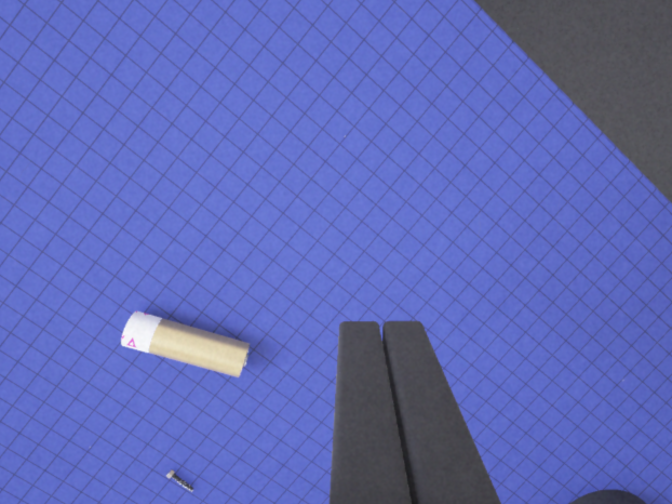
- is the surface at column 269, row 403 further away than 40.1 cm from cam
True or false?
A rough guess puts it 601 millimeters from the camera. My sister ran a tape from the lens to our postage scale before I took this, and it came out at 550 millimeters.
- false
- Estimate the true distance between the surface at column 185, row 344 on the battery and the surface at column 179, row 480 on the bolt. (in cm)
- As the crow flies, the surface at column 185, row 344 on the battery to the surface at column 179, row 480 on the bolt is 10.5 cm.
